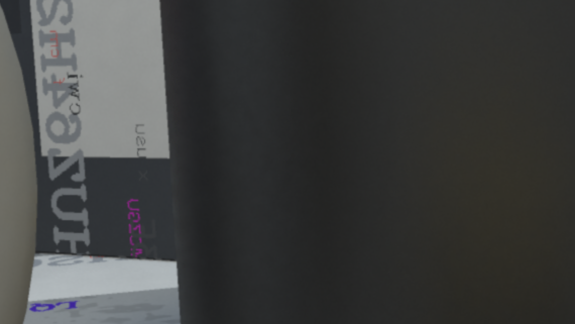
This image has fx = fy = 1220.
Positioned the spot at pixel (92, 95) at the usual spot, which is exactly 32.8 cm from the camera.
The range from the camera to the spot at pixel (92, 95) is 32.8 cm.
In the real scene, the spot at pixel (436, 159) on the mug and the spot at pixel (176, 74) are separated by 4.1 cm, point to point.
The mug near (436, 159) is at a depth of 14.1 cm.
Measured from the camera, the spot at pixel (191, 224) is 16.3 cm away.
